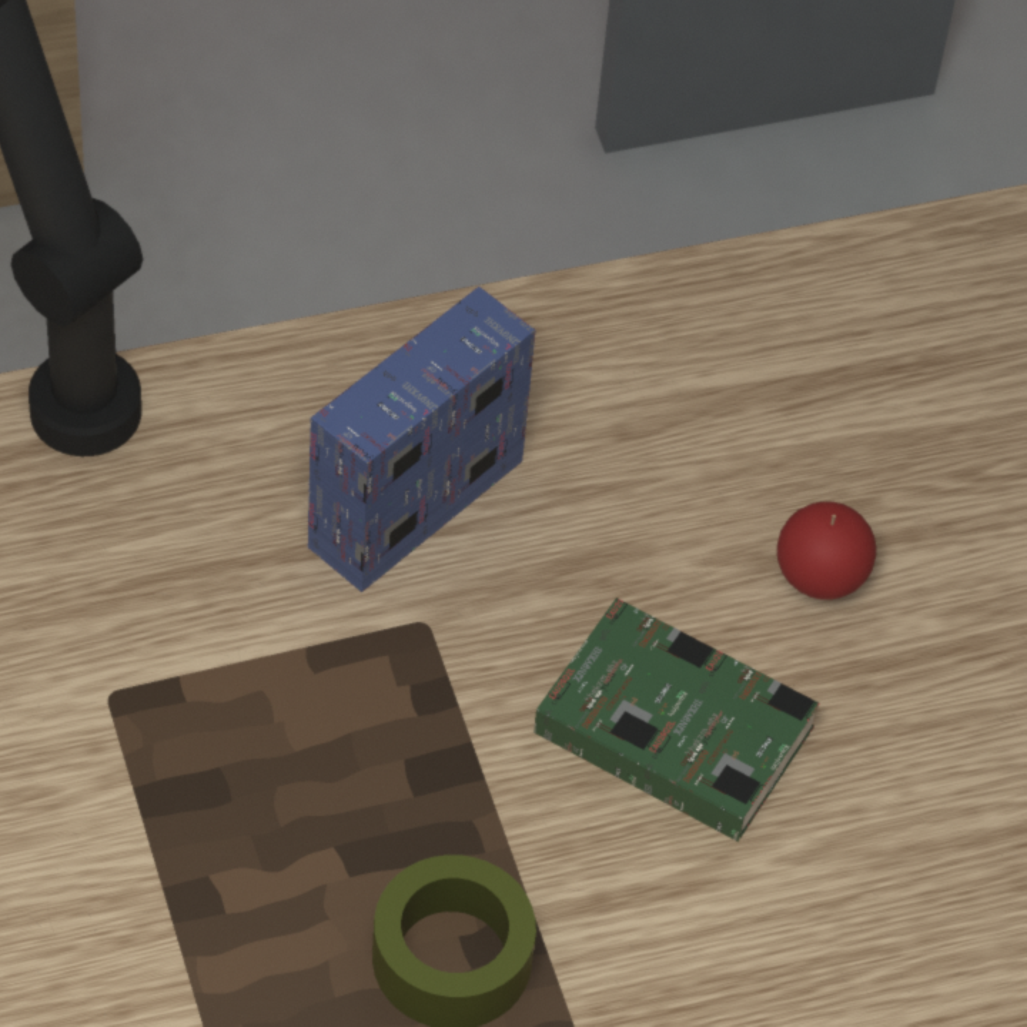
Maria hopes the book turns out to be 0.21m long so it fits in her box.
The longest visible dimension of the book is 0.18m.
